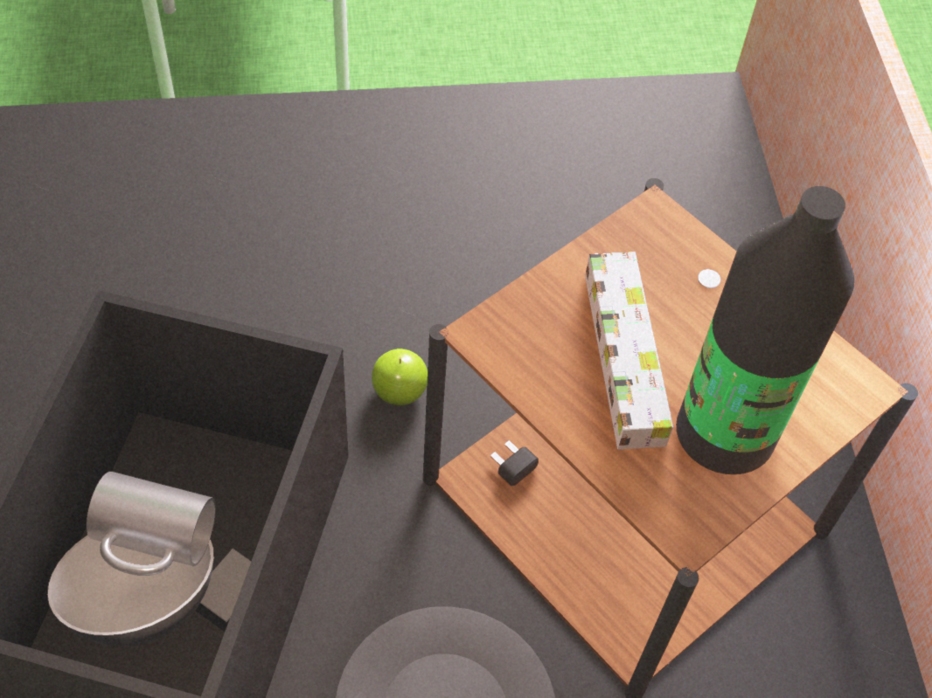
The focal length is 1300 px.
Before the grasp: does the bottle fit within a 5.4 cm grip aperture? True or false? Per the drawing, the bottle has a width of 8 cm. false
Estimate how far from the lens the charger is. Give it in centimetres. 132.4 cm
